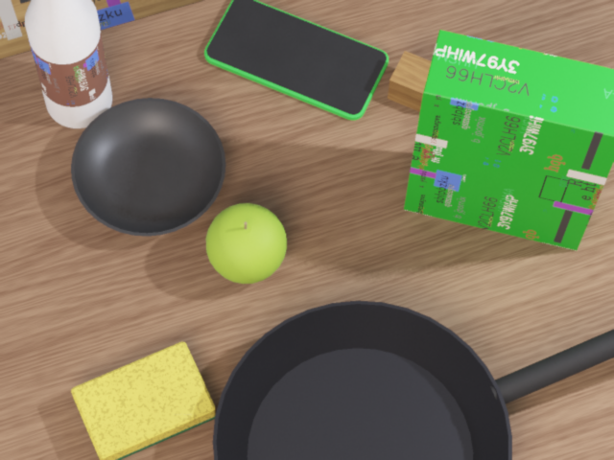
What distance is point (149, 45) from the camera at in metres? 1.5 meters
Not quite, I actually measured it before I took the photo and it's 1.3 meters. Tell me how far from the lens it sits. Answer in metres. 1.3 meters
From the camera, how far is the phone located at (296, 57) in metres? 1.3 meters
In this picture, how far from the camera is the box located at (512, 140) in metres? 1.1 meters
